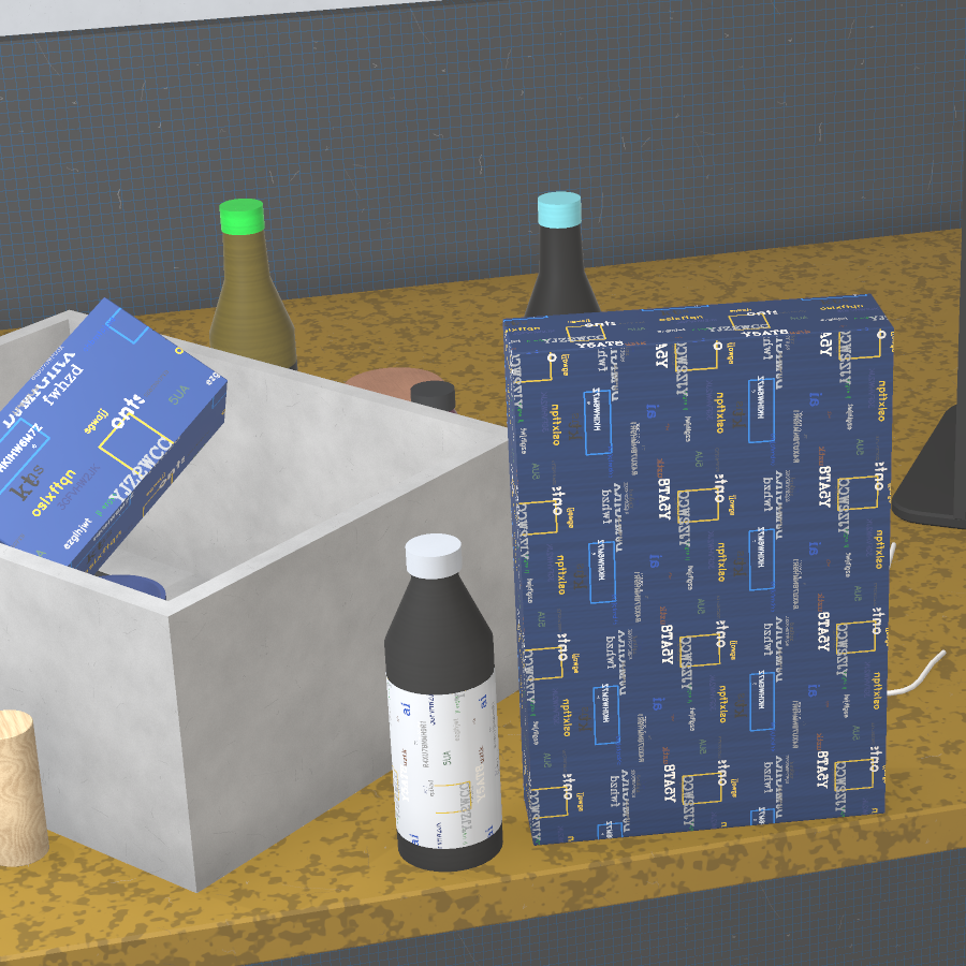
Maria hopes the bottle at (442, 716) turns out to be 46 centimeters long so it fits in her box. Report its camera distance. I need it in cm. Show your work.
Actual span ≈ 19.3 cm
Opposite edges: (433, 533), (451, 871)
Apparent span = √((451 − 433)² + (871 − 533)²) = 338 px
Focal length ≈ 2640 px
Depth = focal length × actual span / apparent span = 2640 × 19.3 / 338 = 150.7 cm
